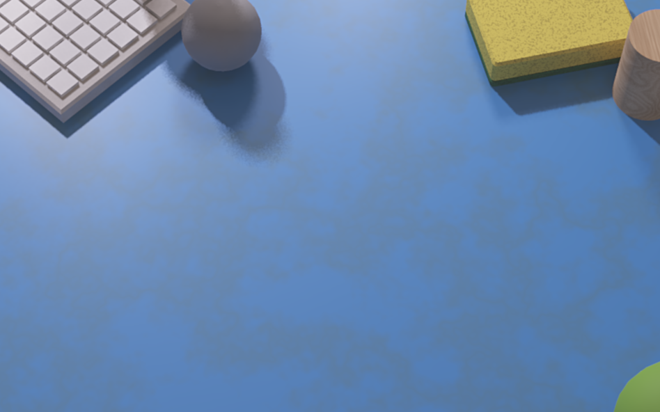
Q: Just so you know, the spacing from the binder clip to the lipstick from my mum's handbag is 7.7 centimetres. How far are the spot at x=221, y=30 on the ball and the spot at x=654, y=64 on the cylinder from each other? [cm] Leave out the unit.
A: 29.1
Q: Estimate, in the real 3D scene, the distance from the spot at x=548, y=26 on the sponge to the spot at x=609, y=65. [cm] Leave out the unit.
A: 5.4
